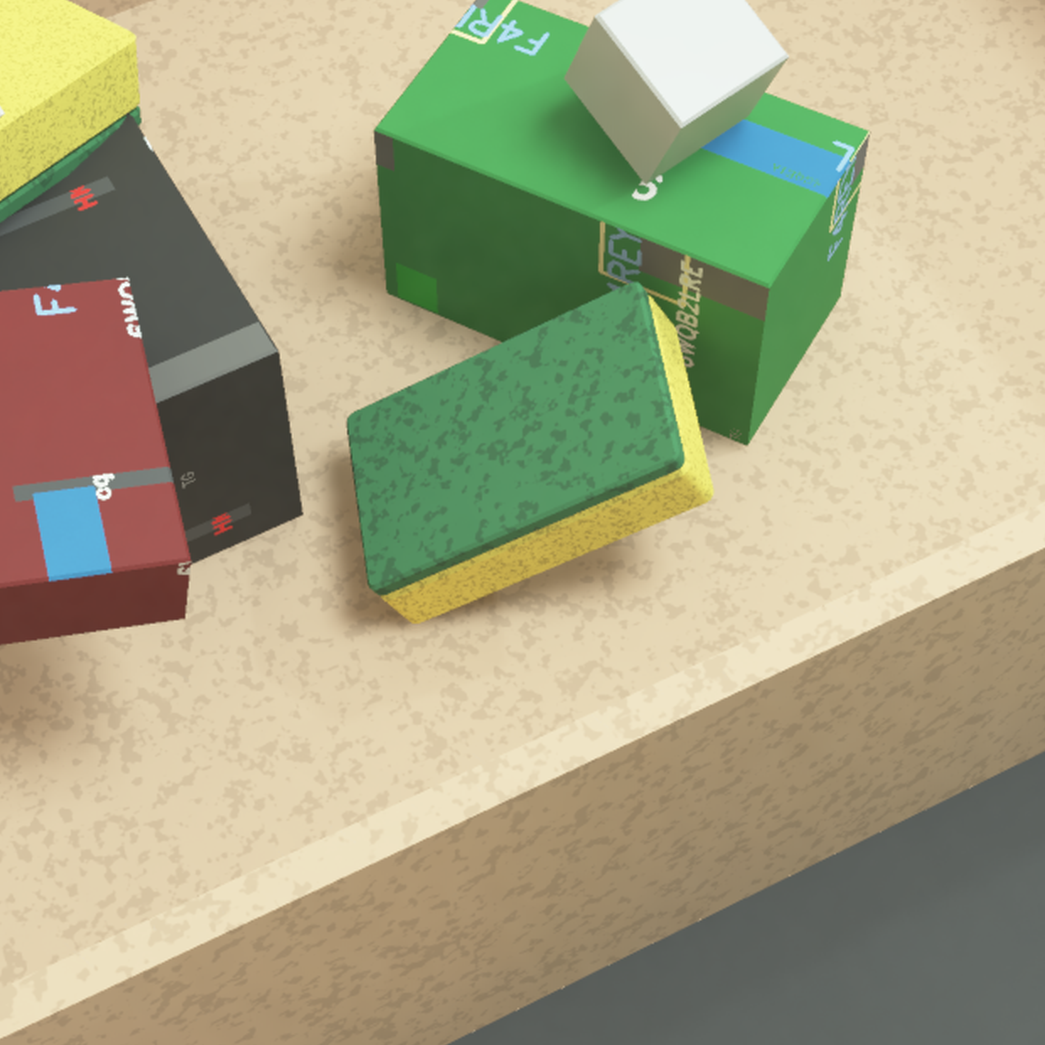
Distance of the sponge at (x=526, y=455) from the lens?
~0.625m
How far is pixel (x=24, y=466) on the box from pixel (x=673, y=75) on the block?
~0.203m
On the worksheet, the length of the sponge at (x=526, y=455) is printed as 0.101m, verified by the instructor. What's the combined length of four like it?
0.404m
